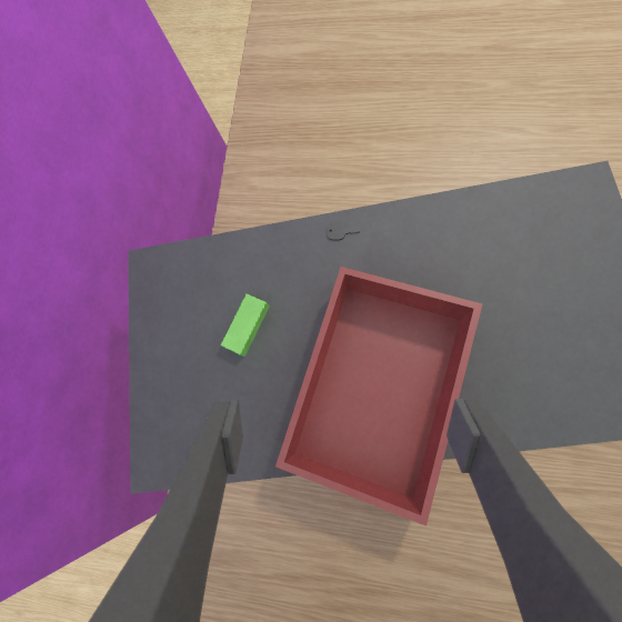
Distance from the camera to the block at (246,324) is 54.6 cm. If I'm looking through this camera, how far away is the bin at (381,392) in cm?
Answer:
around 51.6 cm
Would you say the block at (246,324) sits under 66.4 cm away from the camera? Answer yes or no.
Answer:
yes
